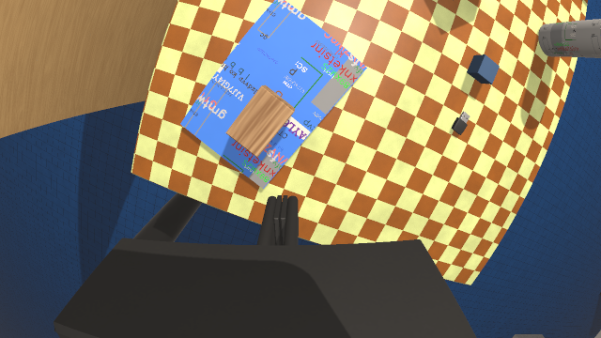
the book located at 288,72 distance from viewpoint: 12.7 inches
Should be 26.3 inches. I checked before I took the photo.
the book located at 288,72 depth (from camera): 26.3 inches
